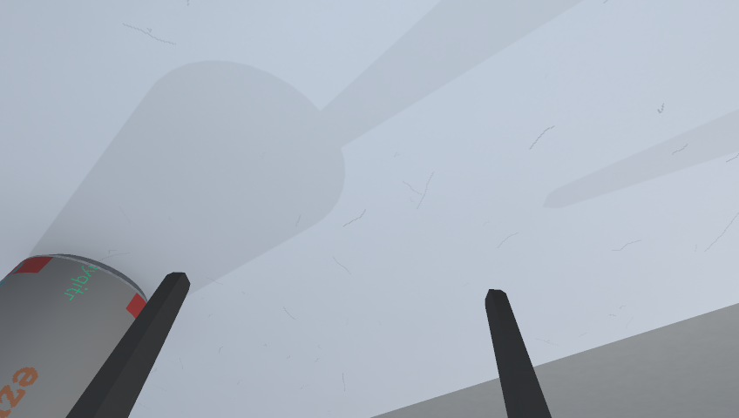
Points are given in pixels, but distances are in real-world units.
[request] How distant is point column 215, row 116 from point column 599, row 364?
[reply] 92.2 in
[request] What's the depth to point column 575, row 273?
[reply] I'd estimate 5 in.
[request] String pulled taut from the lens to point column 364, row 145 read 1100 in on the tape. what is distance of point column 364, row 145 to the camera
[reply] Roughly 3.9 in. The 1100 in figure must have the wrong number or unit.
